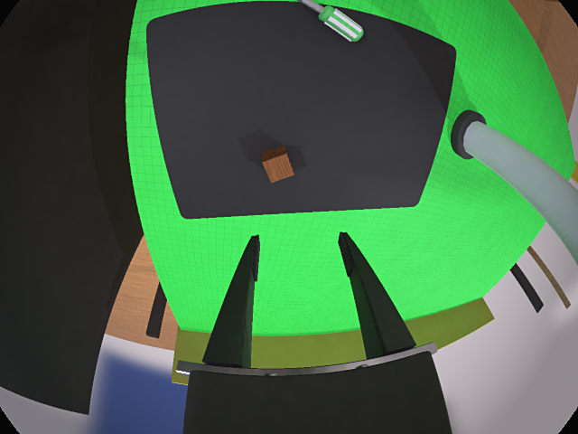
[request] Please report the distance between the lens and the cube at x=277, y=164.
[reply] It's 250 mm away.
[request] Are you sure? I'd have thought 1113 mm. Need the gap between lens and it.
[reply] Somewhere near 250 mm.
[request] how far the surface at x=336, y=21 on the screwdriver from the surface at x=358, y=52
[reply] 54 mm or so.
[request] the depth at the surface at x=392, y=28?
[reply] Close to 174 mm.
